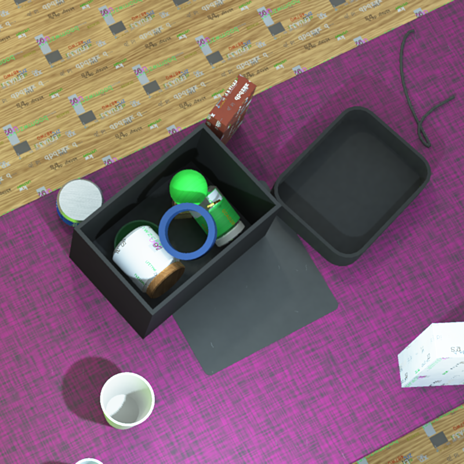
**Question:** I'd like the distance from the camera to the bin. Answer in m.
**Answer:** 2.87 m.

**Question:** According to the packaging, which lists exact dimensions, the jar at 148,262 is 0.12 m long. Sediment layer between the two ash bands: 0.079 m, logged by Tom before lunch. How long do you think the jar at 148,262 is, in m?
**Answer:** 0.12 m.

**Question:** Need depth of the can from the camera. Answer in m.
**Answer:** 2.81 m.

